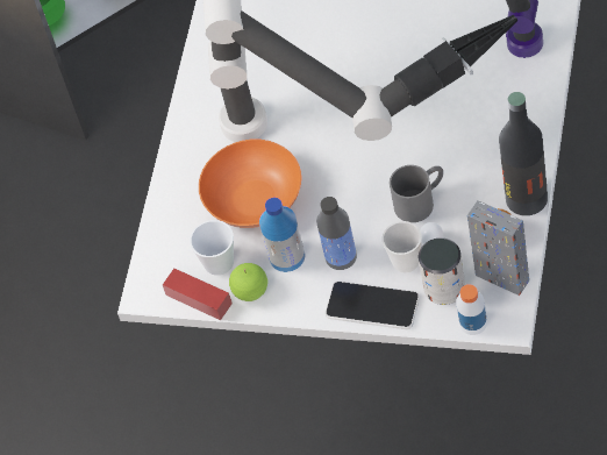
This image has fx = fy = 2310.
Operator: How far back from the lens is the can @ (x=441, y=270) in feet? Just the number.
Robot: 13
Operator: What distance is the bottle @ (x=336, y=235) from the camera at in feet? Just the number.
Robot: 13.2
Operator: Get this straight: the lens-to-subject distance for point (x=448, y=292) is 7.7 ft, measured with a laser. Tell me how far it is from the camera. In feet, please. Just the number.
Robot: 7.7
